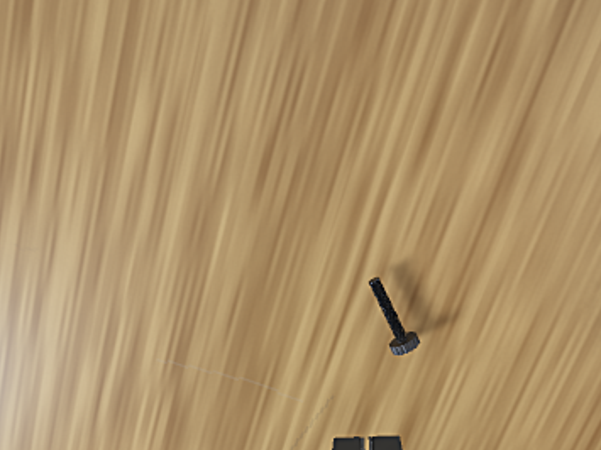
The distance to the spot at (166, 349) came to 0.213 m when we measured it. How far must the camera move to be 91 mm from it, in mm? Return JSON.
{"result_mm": 122}
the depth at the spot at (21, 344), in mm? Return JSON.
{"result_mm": 223}
